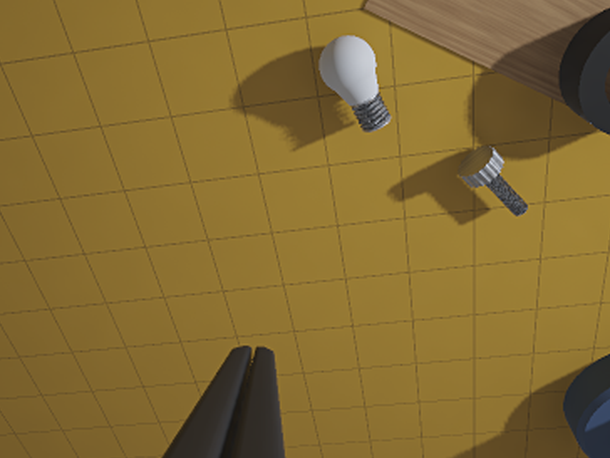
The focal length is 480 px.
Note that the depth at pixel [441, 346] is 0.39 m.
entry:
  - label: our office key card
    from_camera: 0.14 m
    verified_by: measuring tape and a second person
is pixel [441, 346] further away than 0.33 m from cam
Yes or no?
Yes
